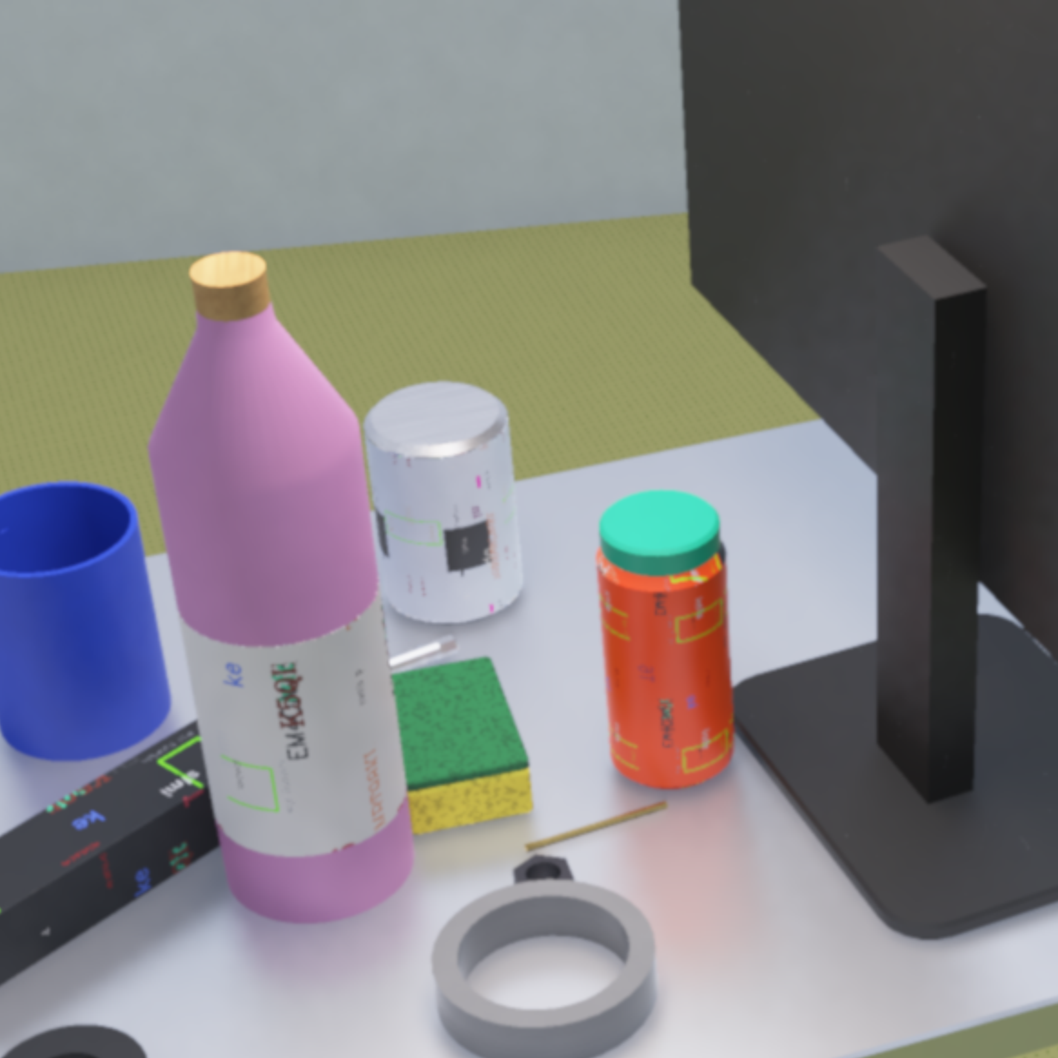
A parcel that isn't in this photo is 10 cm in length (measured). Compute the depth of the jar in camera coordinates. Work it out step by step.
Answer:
Actual size: about 14.6 cm
Edge pixels: (658, 490), (670, 787)
Size in the image = sqrt((670 - 658)^2 + (787 - 490)^2) = 297 px
Focal length: about 2720 px
Depth = focal length * actual size / size in the image = 2720 * 14.6 / 297 = 133.7 cm
